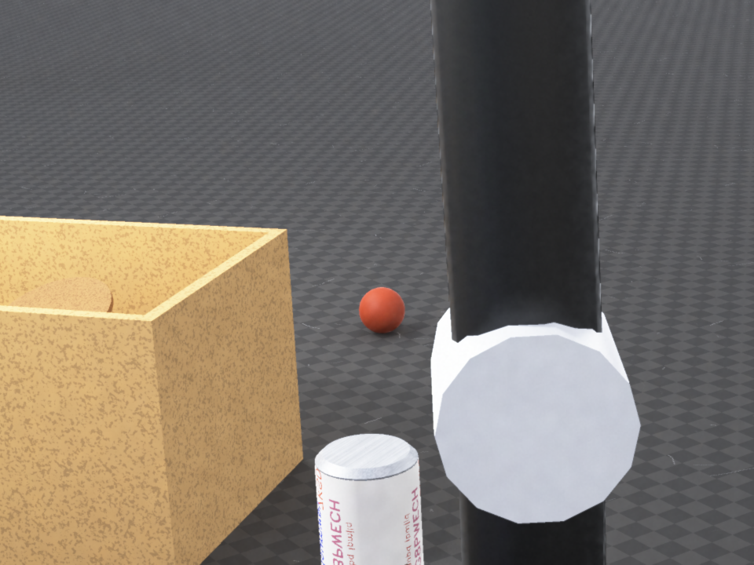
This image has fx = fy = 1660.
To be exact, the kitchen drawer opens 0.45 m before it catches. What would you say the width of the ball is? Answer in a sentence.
The ball has a width of 0.04 m.
